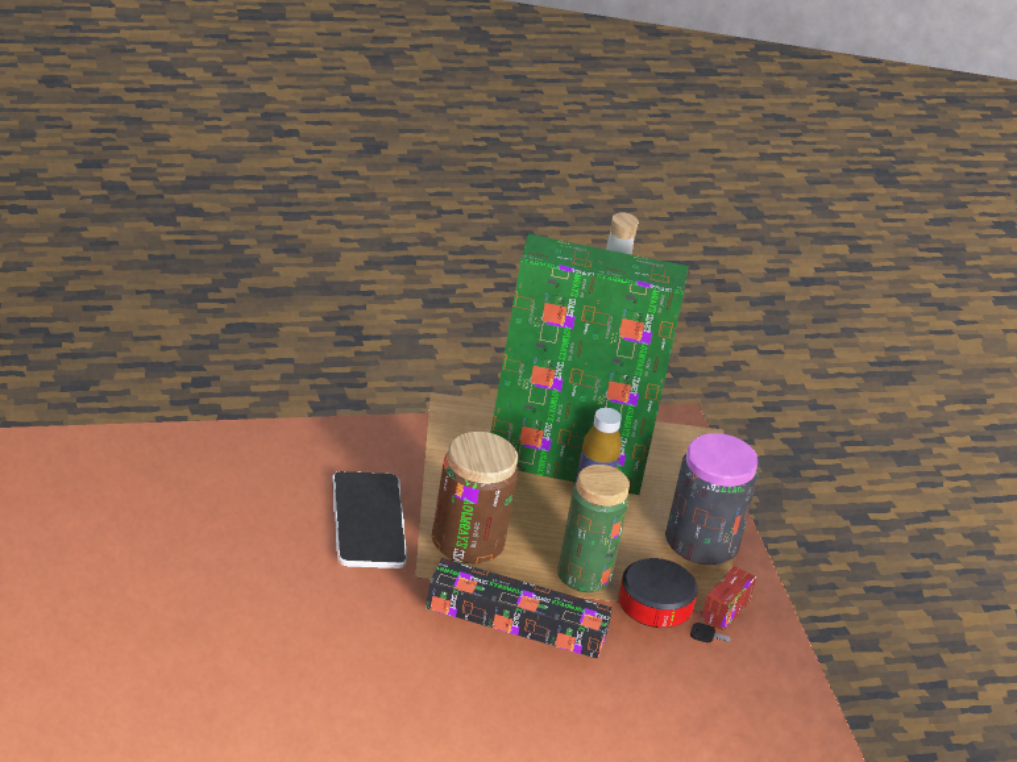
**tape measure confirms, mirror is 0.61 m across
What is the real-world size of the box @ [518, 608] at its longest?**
0.2 m

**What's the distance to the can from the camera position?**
2.88 m

